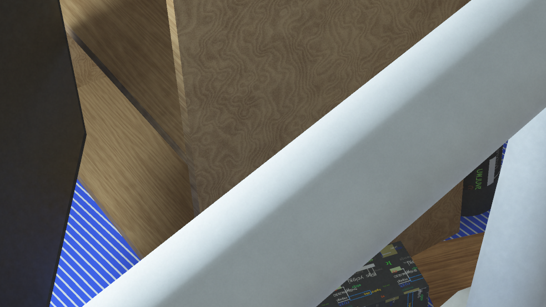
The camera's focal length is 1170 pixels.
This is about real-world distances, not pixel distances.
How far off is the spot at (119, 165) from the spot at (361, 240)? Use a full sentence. Between the spot at (361, 240) and the spot at (119, 165), the distance is 74.9 cm.
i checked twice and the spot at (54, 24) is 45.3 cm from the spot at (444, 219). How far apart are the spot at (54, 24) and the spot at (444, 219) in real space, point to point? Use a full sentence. The 3D distance between the spot at (54, 24) and the spot at (444, 219) comes to 45.3 cm.
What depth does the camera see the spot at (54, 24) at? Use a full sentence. The z-distance from the camera to the spot at (54, 24) is 107.7 cm.
